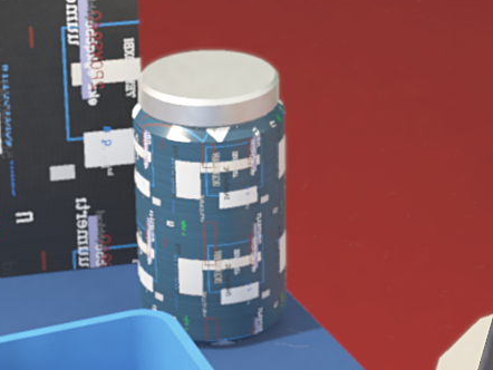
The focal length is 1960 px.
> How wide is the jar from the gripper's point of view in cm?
My estimate is 7.4 cm.
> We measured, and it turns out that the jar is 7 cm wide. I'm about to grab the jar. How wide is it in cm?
That's given as 7 cm.
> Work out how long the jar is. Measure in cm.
It's 14 cm long.
